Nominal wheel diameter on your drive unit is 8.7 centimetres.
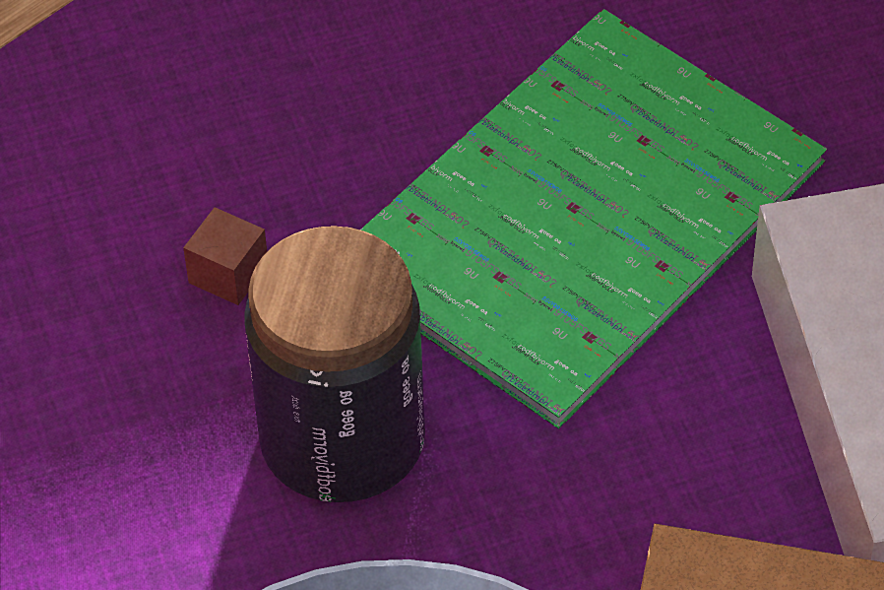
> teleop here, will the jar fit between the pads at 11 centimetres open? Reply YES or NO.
YES
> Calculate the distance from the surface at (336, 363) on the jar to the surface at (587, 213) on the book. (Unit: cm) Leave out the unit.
22
